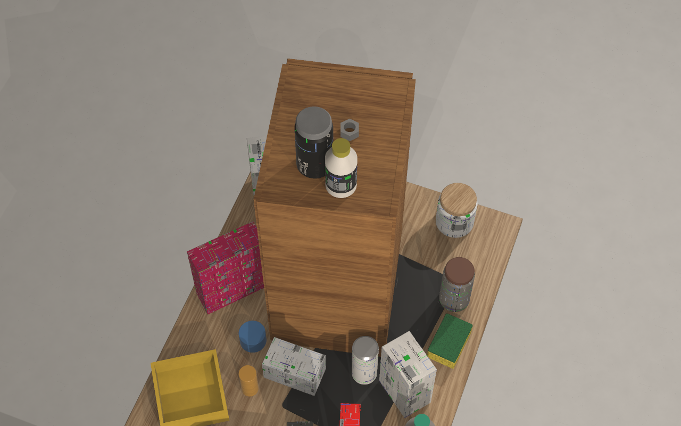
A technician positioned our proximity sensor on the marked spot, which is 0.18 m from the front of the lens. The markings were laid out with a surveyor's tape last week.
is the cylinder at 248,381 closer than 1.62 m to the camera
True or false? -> false
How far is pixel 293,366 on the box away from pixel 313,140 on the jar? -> I get 0.64 m.
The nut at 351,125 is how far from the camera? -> Its depth is about 2.08 m.
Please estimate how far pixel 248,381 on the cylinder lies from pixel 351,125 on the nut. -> roughly 0.61 m
